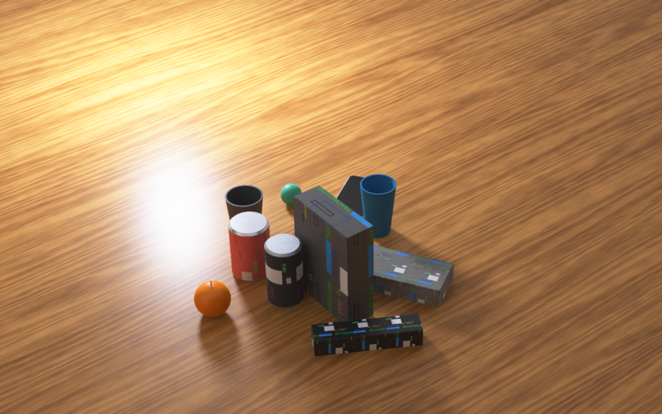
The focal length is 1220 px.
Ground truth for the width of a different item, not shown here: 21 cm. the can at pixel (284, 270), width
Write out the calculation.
Distance ≈ 213.2 cm
Endpoints: (265, 271), (302, 270)
Apparent span = √((302 − 265)² + (271 − 270)²) = 37 px
True span = distance × apparent span ÷ focal length = 213.2 × 37 ÷ 1220 = 6.5 cm
